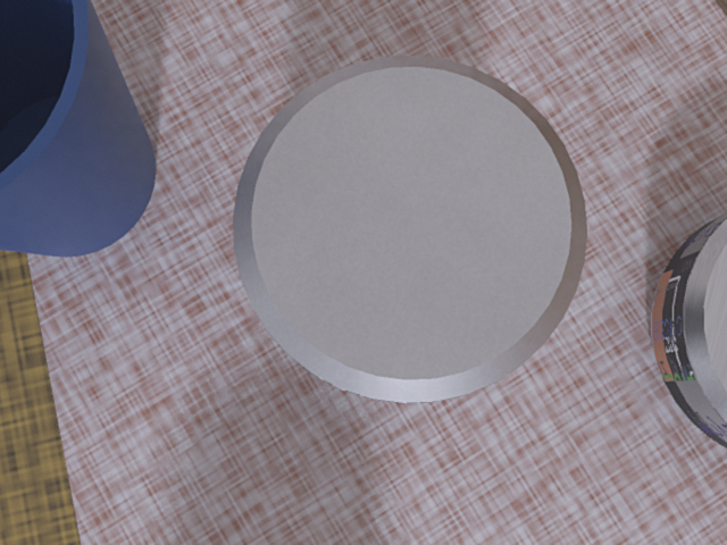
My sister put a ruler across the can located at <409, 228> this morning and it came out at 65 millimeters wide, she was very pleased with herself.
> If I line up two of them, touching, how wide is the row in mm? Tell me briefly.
That comes to 130 millimeters.
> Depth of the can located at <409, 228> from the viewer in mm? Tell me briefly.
The distance between the lens and the can located at <409, 228> is 142 millimeters.
